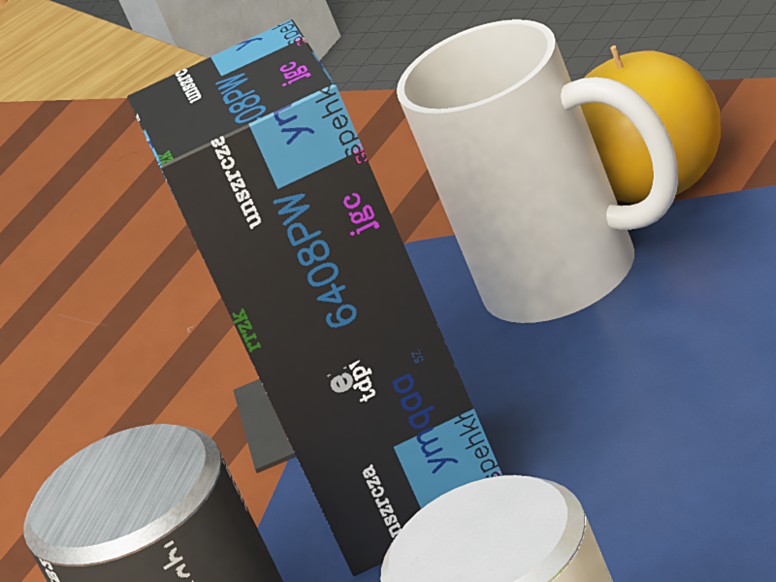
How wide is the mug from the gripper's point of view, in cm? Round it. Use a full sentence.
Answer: The width across the mug works out to 10 cm.
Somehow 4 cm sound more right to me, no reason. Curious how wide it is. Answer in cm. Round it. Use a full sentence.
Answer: Width-wise, the mug comes in at 10 cm.
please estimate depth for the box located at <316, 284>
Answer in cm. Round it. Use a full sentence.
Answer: The distance from the camera to the box located at <316, 284> is 105 cm.
